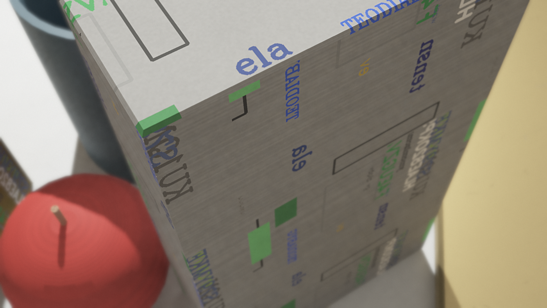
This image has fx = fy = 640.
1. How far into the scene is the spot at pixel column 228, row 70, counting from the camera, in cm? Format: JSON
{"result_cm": 11.4}
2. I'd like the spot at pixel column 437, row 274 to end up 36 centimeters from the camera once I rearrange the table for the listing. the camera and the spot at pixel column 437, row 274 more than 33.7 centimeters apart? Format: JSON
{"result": false}
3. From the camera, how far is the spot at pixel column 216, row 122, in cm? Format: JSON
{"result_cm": 11.6}
